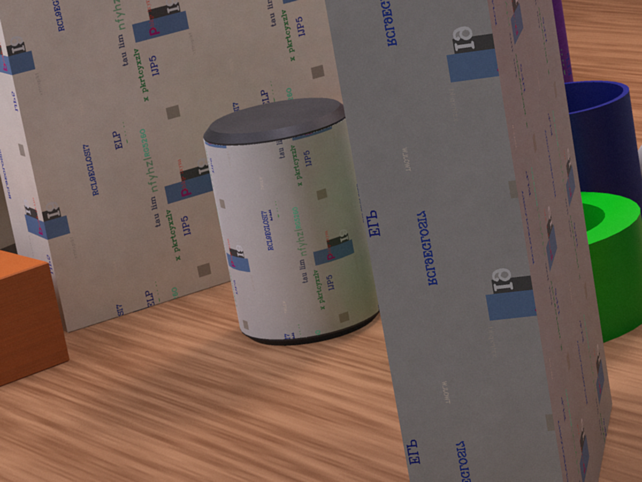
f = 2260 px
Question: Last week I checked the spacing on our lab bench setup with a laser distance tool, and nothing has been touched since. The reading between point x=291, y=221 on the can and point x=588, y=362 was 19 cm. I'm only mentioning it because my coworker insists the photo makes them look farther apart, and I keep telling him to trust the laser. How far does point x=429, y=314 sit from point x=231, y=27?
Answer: 37.6 cm

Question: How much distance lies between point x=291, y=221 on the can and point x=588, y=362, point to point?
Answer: 19 cm

